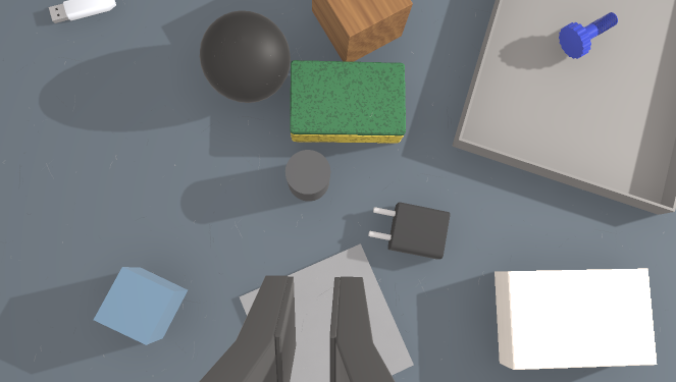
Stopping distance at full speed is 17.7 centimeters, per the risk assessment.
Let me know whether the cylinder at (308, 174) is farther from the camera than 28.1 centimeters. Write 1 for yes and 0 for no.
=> 1
